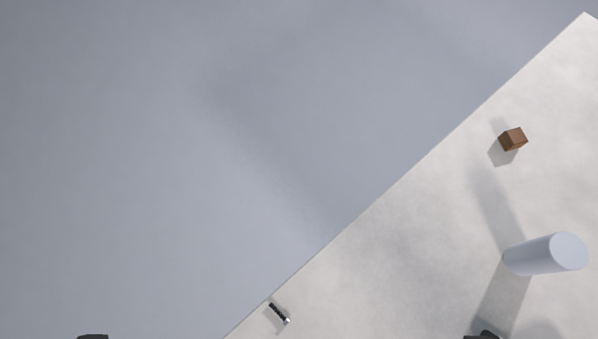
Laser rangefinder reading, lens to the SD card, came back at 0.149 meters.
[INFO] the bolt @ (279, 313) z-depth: 0.364 meters
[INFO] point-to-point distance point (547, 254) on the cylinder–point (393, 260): 0.144 meters
